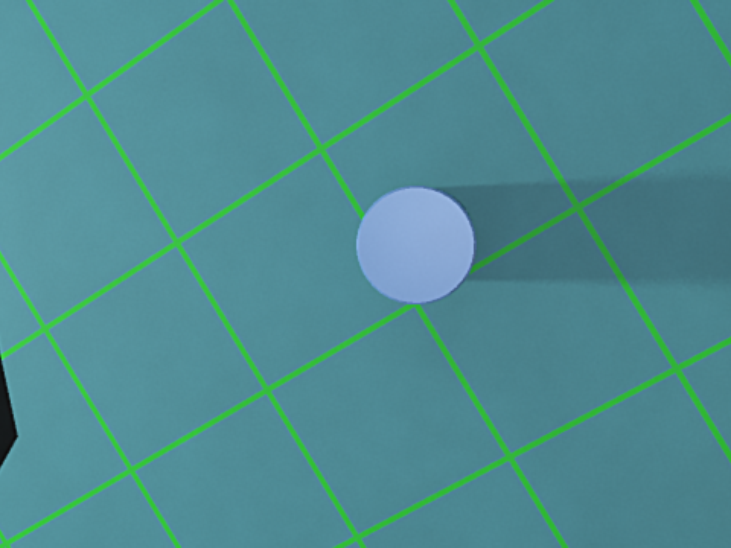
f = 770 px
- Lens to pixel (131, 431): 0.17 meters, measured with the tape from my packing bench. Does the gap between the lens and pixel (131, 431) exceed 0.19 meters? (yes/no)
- no
